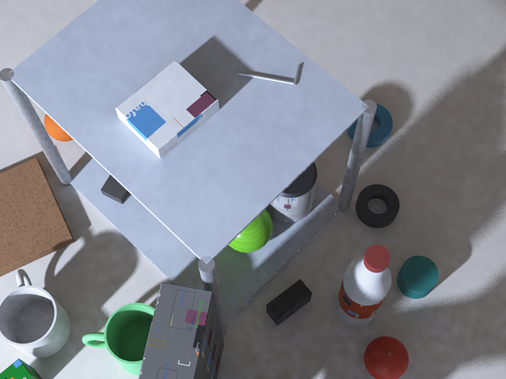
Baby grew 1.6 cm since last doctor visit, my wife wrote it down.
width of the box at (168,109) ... 9.3 cm
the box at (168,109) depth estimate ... 90.9 cm
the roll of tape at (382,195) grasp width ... 6.2 cm
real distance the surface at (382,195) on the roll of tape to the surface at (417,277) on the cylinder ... 14.1 cm
